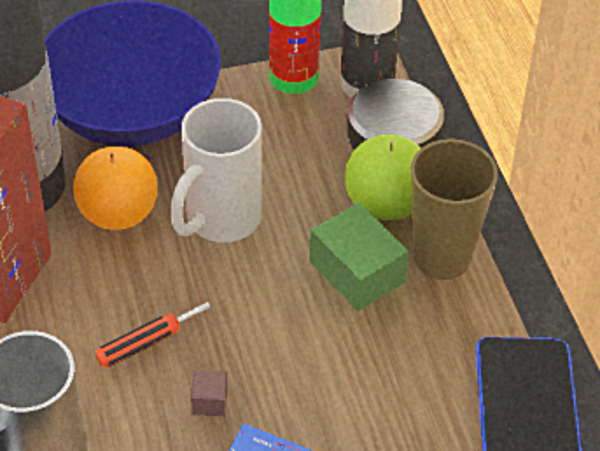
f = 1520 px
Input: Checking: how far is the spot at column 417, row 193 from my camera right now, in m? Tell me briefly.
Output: Maybe 1.202 metres.
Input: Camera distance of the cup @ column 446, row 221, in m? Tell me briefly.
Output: 1.205 metres.
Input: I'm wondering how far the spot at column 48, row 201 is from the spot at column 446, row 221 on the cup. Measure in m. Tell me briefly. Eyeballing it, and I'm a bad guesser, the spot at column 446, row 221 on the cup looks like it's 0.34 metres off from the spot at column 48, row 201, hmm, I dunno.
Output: Roughly 0.351 metres in a straight line.
